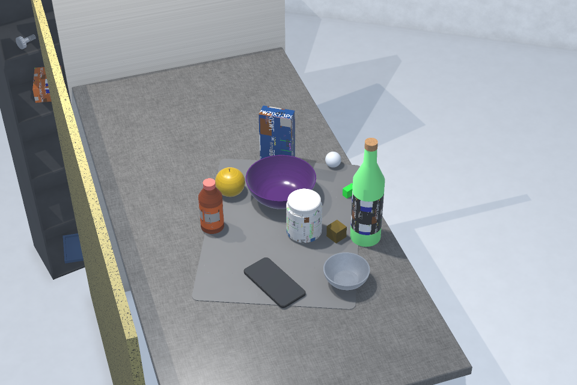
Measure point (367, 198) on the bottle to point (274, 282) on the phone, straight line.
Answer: 29 centimeters.
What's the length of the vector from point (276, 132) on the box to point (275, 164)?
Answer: 9 centimeters.
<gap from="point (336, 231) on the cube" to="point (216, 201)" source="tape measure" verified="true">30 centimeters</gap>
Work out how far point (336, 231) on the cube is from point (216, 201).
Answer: 30 centimeters.
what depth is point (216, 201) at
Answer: 240 centimeters.
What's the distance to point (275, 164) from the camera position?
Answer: 259 centimeters.
